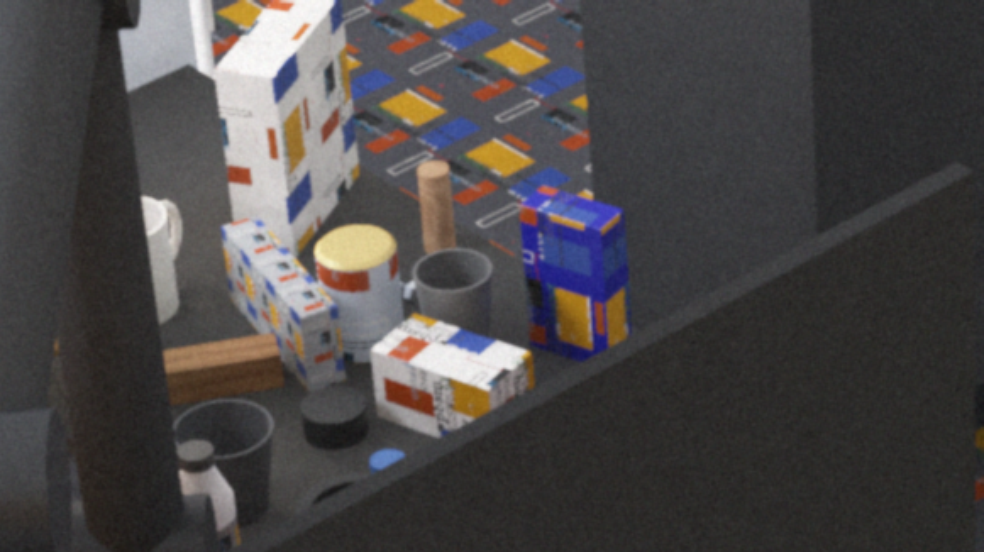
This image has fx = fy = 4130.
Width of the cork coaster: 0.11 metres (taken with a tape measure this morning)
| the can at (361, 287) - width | 0.07 metres. |
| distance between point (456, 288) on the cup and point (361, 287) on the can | 0.09 metres. |
